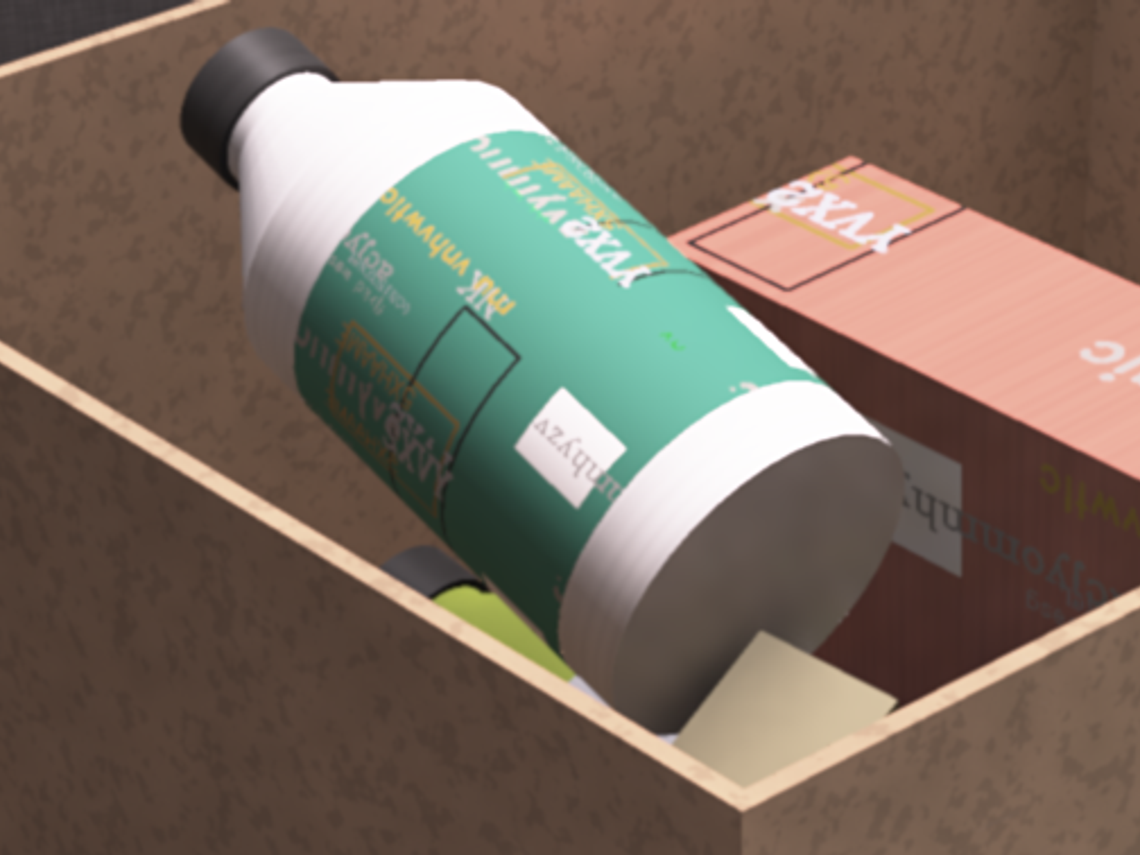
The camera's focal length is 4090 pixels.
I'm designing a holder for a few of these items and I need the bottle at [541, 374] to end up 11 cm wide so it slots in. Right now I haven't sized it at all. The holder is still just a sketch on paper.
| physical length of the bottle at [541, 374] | 16.4 cm |
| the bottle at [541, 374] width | 6.8 cm |
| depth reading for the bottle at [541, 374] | 72.1 cm |
